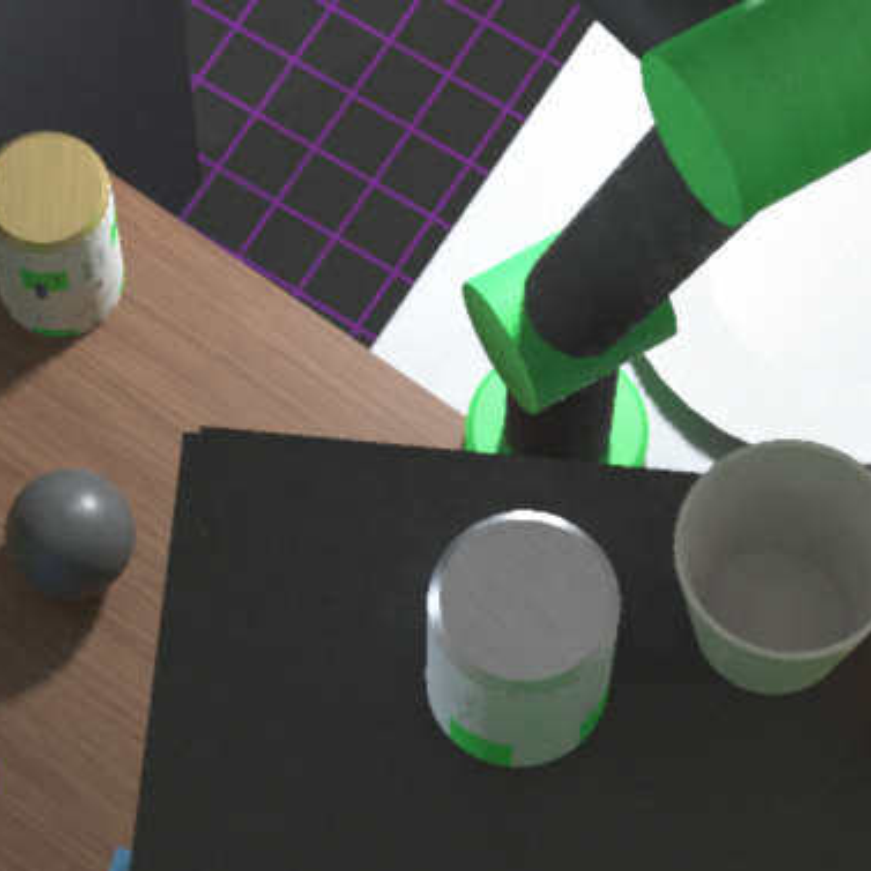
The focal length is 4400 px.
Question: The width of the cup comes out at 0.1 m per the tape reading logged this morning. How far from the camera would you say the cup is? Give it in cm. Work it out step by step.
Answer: Real size ≈ 10.0 cm (from the question)
Endpoints: (698, 641), (869, 470)
Apparent size = sqrt((869 - 698)^2 + (641 - 470)^2) = 242 px
Depth = focal length * real size / apparent size = 4400 * 10.0 / 242 = 181.8 cm
